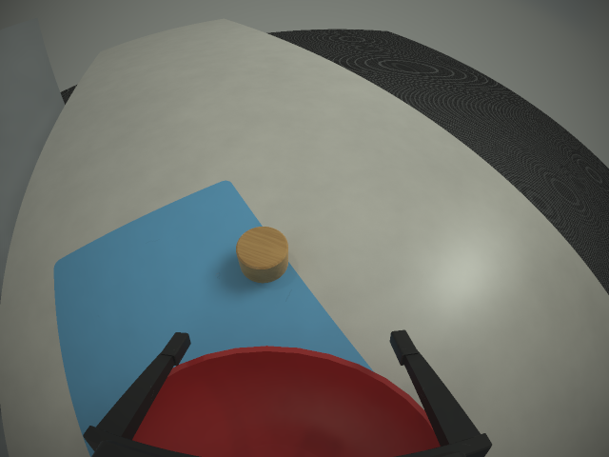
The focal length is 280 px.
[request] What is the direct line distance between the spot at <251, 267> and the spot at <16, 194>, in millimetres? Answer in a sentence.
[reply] They're about 881 mm apart.
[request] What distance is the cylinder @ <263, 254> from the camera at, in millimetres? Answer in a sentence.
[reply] I'd say 203 mm.
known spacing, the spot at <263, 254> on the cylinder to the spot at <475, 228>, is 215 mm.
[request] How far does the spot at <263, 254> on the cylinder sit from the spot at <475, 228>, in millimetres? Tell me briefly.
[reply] 215 mm
